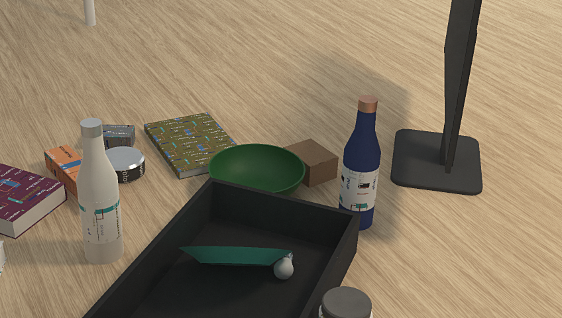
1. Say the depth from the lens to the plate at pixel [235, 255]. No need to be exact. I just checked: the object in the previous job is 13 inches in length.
approx. 40 inches
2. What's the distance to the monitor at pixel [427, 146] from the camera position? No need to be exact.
approx. 58 inches
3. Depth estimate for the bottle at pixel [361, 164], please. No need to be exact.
approx. 45 inches
